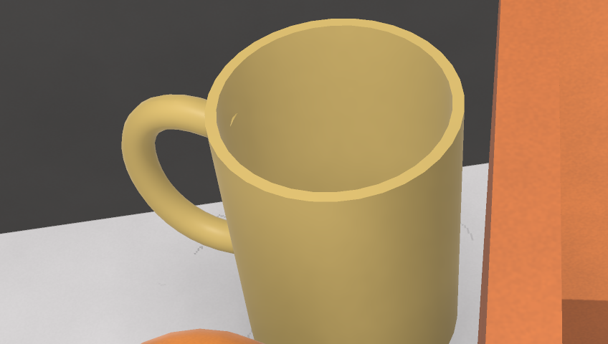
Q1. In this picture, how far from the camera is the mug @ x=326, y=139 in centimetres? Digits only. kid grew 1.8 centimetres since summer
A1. 32.1

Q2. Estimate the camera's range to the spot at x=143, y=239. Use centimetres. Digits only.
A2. 36.2

